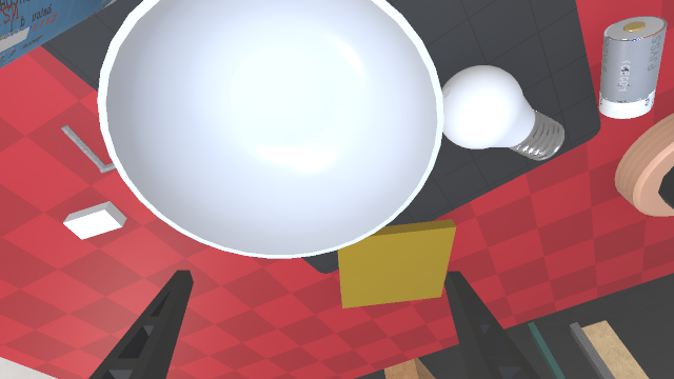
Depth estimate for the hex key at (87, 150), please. 21.9 centimetres.
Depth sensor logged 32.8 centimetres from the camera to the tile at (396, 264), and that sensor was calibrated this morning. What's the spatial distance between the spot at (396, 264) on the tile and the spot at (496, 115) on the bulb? 17.5 centimetres.
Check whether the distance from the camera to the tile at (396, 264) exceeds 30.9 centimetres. Yes.
